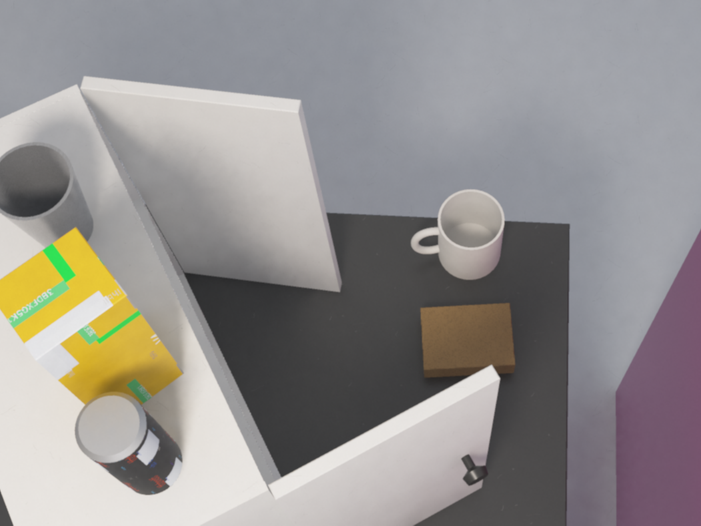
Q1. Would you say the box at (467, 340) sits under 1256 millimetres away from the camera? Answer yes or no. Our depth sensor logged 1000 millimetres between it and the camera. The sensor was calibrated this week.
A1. yes

